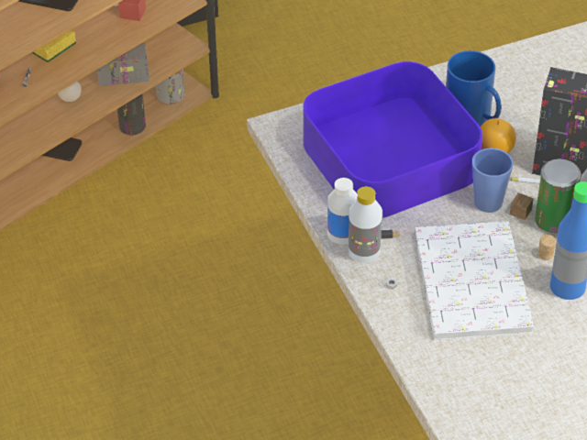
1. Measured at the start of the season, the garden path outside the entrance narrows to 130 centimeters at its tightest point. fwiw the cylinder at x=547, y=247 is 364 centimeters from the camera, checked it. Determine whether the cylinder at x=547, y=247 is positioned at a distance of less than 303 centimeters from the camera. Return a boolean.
False
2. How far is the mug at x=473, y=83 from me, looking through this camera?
Approximately 387 centimeters.
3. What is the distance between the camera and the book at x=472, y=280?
Approximately 360 centimeters.
